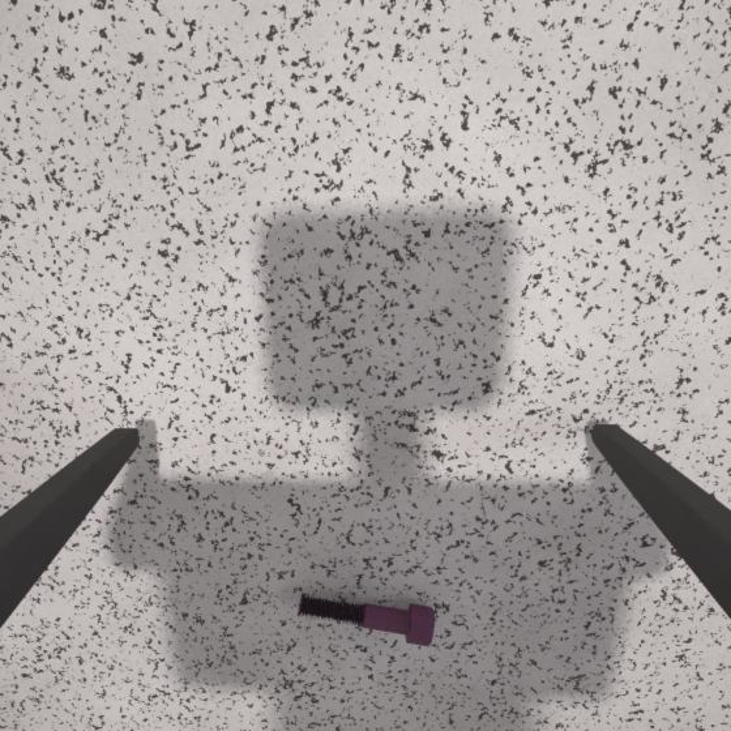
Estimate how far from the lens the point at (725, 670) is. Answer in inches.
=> 5.4 inches
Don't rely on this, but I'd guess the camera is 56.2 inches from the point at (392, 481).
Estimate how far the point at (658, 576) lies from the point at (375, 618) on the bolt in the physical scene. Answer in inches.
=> 2.8 inches
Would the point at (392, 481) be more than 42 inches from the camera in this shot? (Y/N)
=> N
